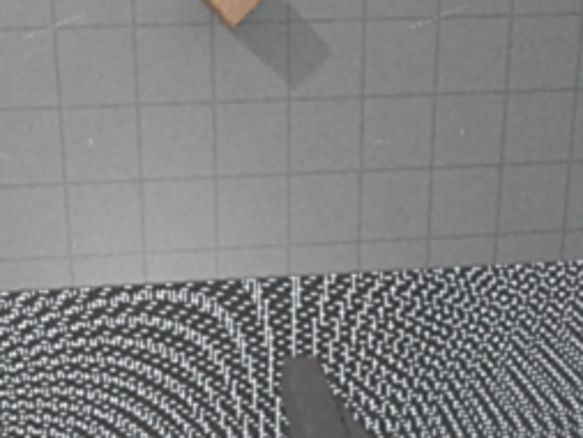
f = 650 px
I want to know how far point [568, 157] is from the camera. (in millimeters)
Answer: Approximately 397 mm.
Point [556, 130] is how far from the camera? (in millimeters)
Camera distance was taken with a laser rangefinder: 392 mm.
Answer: It's 392 mm.
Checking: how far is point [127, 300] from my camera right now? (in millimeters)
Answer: The depth is 1201 mm.
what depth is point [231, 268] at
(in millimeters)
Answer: 366 mm from the camera.
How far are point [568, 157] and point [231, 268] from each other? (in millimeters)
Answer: Straight line: 201 mm.
